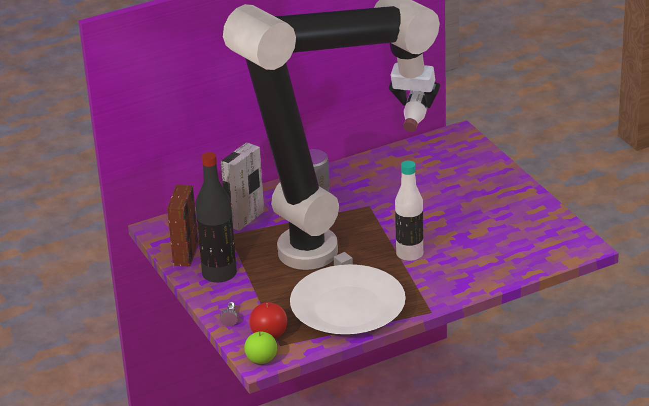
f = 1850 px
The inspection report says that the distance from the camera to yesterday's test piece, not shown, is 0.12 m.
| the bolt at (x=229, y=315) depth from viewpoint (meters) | 3.86 |
